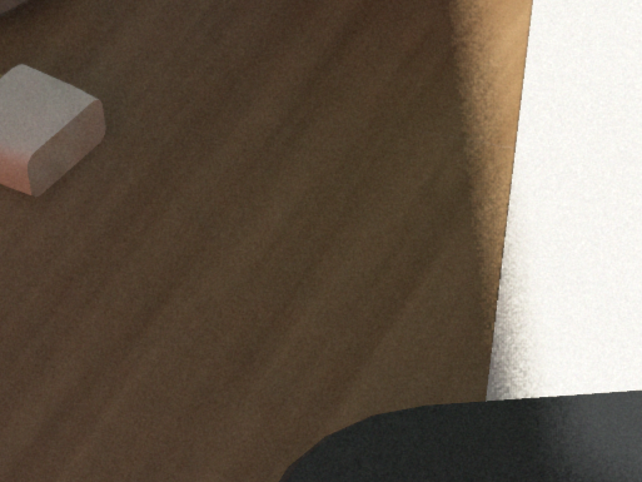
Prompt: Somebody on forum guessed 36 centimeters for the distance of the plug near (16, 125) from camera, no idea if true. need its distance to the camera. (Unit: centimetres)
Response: 50 centimeters.

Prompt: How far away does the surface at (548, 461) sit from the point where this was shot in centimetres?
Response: 43.5 centimeters.

